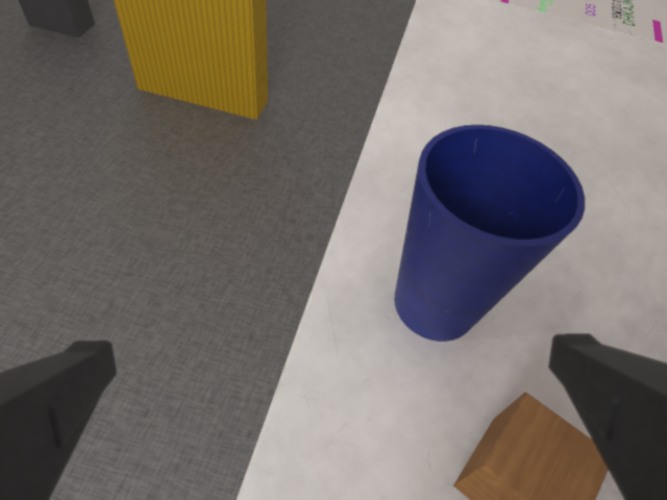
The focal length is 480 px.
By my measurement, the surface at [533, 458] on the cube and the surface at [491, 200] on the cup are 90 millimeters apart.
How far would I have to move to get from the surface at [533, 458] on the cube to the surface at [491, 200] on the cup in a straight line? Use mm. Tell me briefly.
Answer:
I get 90 millimeters.
